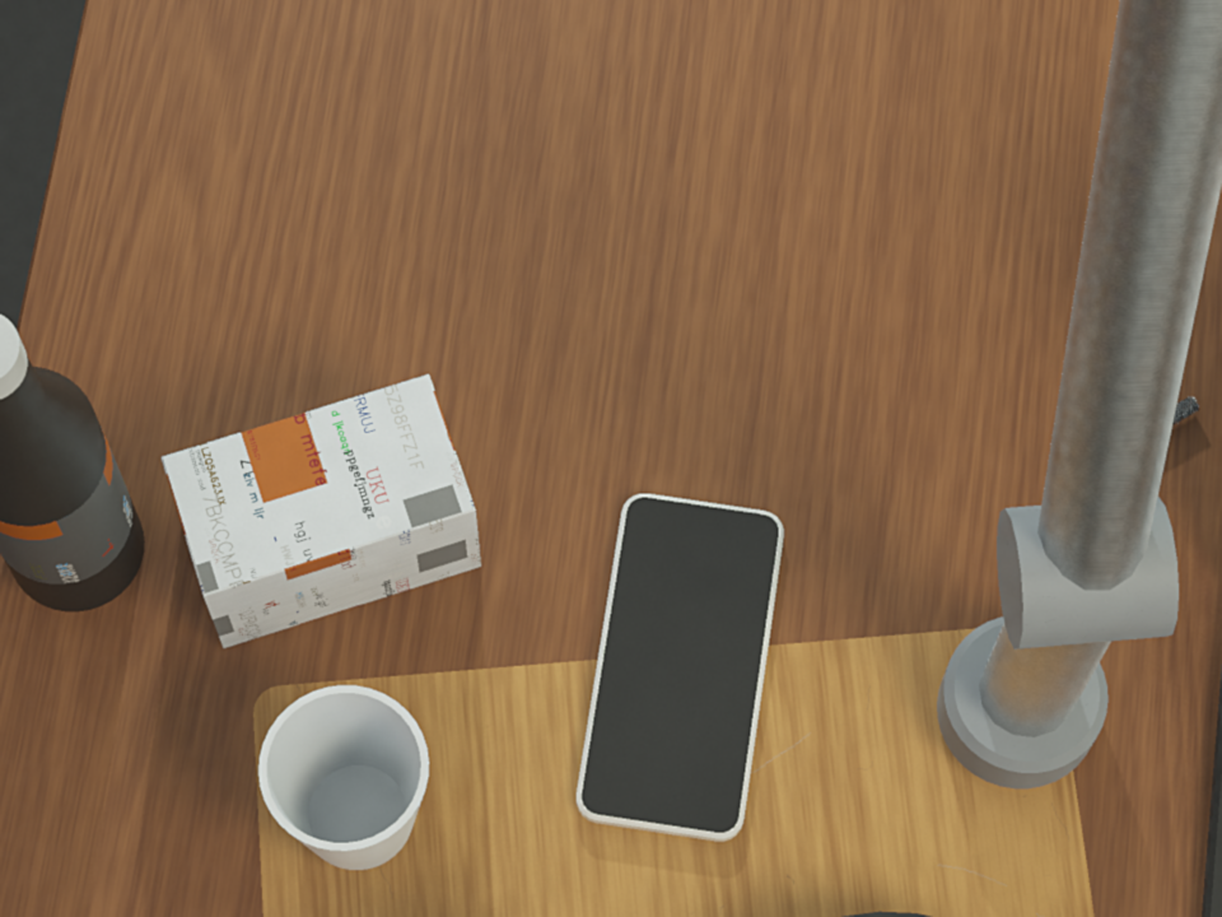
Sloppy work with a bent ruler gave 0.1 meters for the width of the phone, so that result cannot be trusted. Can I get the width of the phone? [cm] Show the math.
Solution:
Distance from the camera ≈ 131.7 cm
Endpoints: (598, 654), (762, 679)
Size in the image = √((762 − 598)² + (679 − 654)²) = 166 px
Focal length ≈ 3050 px
Actual size = distance from the camera × size in the image / focal length = 131.7 × 166 / 3050 = 7.2 cm
